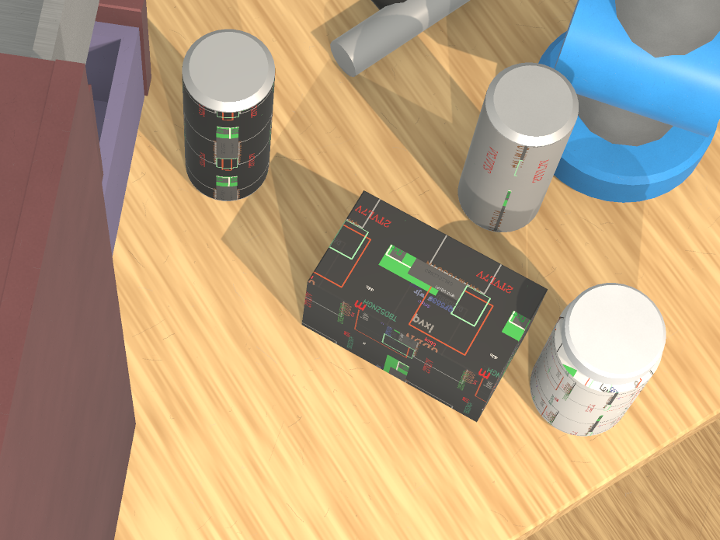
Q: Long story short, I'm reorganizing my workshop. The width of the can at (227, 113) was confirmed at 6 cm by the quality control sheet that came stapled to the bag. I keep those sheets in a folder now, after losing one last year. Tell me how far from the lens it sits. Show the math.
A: Real span ≈ 6.0 cm (given)
Opposite edges: (183, 114), (272, 114)
Apparent span = 272 - 183 = 89 px
Focal length ≈ 1810 px
Distance = focal length * real span / apparent span = 1810 * 6.0 / 89 = 122.0 cm
